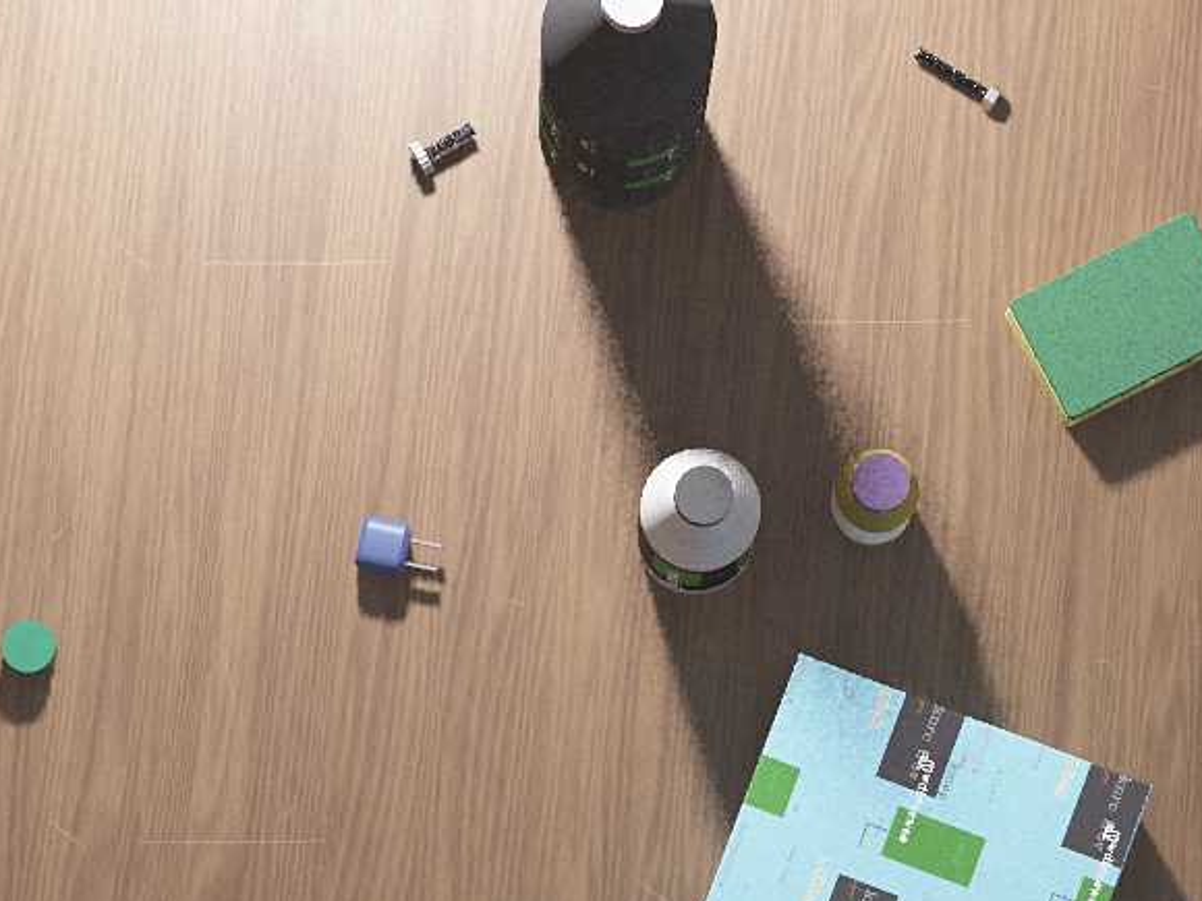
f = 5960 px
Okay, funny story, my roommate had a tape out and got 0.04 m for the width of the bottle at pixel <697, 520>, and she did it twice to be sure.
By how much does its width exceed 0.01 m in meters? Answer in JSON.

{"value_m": 0.03}

